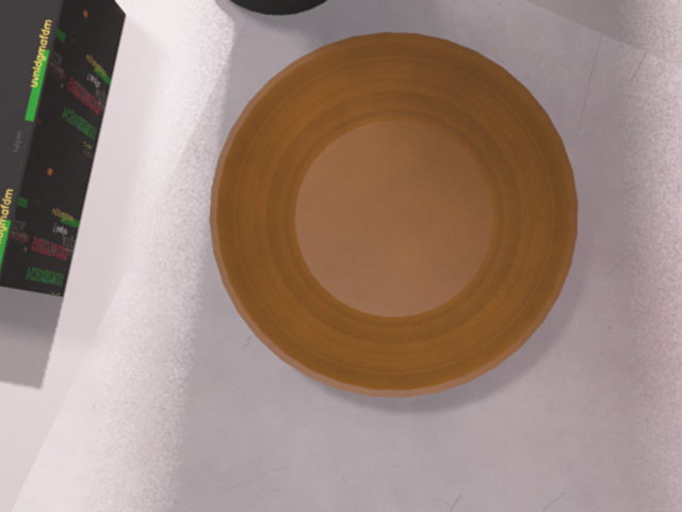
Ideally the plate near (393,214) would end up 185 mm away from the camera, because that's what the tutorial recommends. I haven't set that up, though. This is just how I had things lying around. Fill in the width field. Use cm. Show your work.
Distance from the camera ≈ 42.0 cm
Edge pixels: (210, 214), (577, 214)
Apparent size = 577 - 210 = 367 px
Focal length ≈ 980 px
True size = distance from the camera · apparent size / focal length = 42.0 · 367 / 980 = 15.7 cm
